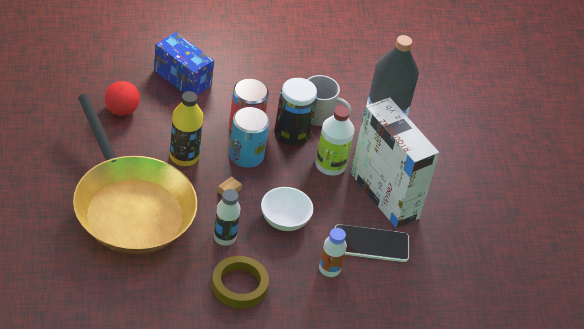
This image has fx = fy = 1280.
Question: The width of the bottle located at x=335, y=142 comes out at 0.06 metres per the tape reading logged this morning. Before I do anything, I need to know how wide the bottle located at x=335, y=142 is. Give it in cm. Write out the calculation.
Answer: Physical size = 6.0 cm (given)
There's nothing to calculate: the width is 6.0 cm.
